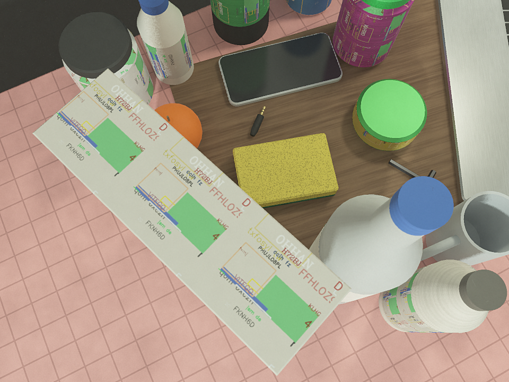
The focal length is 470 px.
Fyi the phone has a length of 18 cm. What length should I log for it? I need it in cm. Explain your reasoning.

Actual size ≈ 18.0 cm (your figure)
There's nothing to calculate: the length is 18.0 cm.
